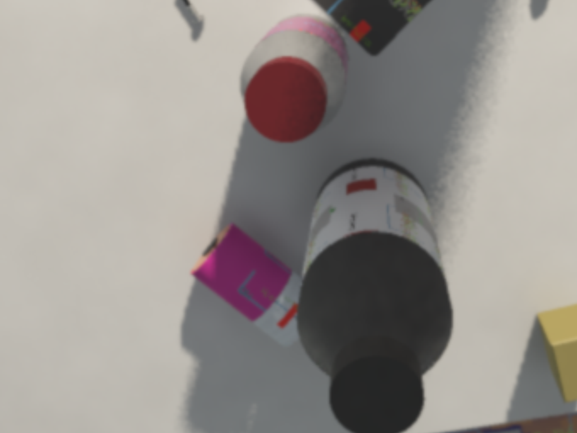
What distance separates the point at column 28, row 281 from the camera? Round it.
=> approximately 44 centimetres
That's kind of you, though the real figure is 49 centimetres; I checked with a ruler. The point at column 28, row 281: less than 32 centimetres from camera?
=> no
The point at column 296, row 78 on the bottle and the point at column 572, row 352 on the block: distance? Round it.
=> approximately 23 centimetres
